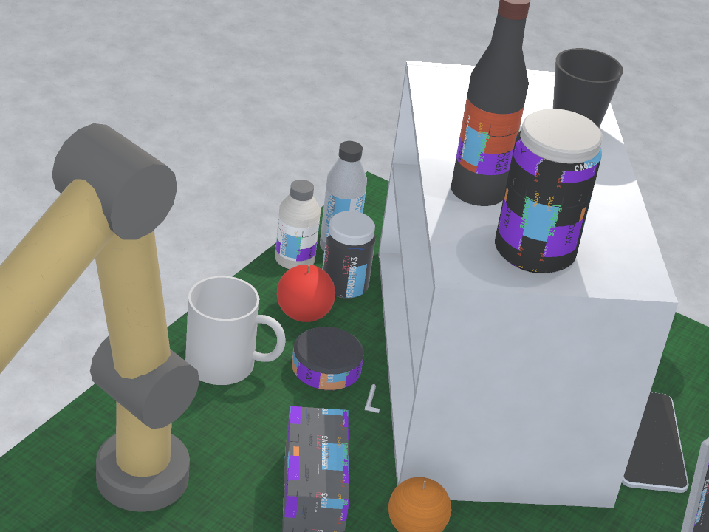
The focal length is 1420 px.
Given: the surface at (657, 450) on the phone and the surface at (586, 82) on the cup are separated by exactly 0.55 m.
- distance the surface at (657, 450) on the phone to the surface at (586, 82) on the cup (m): 0.55
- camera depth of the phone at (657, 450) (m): 2.08
